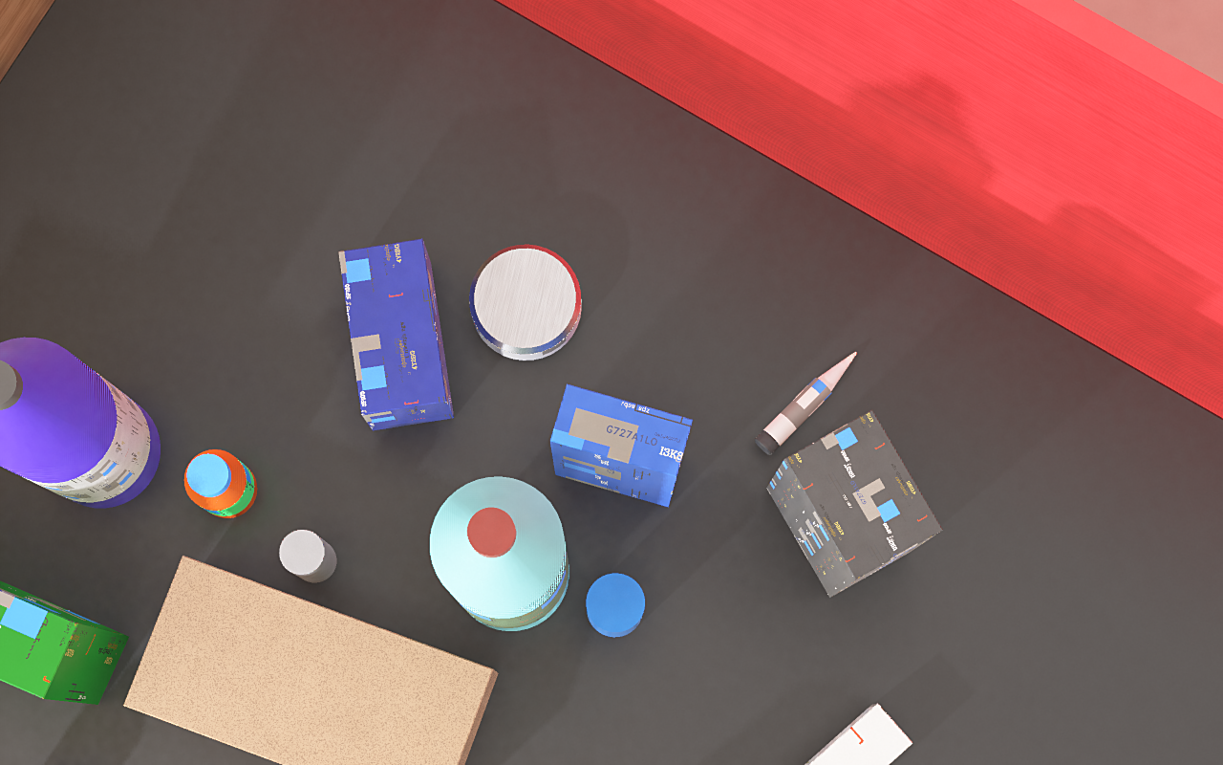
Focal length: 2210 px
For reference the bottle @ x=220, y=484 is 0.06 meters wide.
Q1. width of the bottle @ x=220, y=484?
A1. No need to estimate: it's 0.06 meters.

